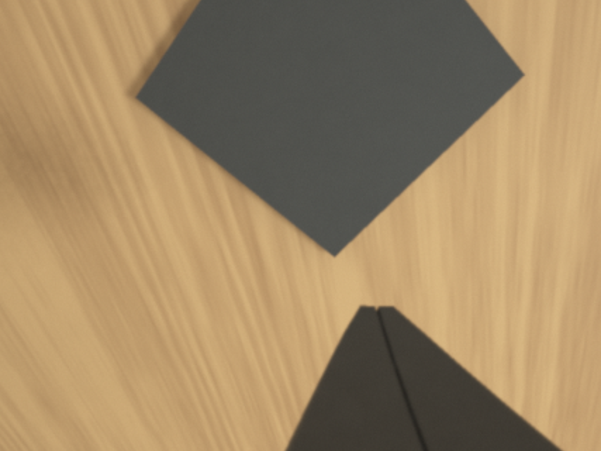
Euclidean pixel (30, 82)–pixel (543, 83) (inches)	7.8
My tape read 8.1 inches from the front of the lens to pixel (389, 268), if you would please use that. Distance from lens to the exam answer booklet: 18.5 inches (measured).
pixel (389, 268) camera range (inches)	8.1
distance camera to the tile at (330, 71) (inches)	6.5
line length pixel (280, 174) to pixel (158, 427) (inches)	6.9
